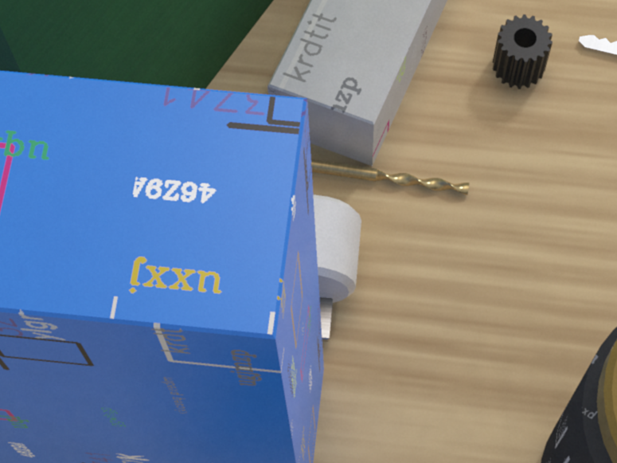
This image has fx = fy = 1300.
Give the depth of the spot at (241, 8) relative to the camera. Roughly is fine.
21 inches.
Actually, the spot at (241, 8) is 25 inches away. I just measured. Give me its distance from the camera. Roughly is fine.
25 inches.
